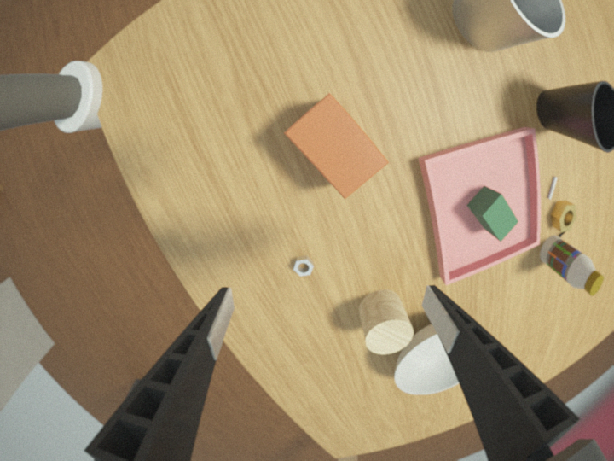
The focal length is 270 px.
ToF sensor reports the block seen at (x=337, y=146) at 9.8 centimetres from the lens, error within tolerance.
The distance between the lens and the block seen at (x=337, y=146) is 9.8 centimetres.
